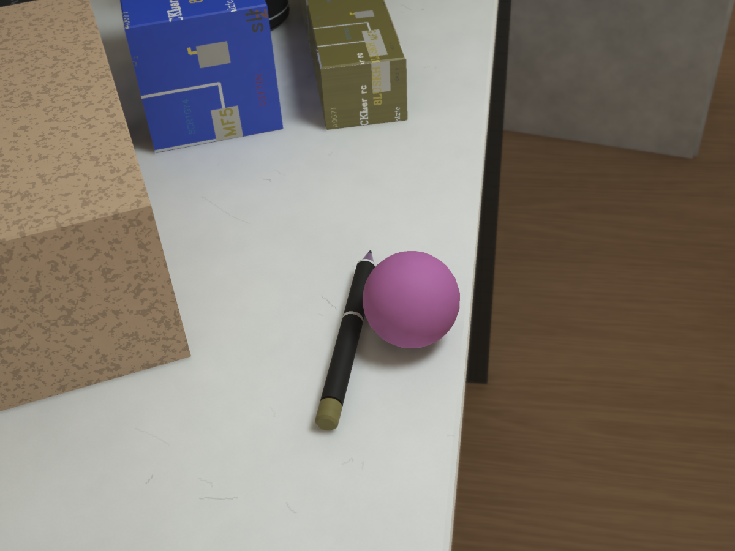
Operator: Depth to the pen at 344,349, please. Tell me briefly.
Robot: Estimated at 36 centimeters.
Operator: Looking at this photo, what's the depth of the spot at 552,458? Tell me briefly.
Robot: Somewhere near 116 centimeters.
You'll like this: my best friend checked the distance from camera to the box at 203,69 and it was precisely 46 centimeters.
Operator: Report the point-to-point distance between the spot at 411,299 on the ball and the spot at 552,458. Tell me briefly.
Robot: It comes to 88 centimeters.
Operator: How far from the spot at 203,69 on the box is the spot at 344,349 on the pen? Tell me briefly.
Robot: 19 centimeters
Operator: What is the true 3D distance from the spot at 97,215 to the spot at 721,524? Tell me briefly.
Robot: It comes to 98 centimeters.
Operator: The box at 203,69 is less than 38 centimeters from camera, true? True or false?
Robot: false
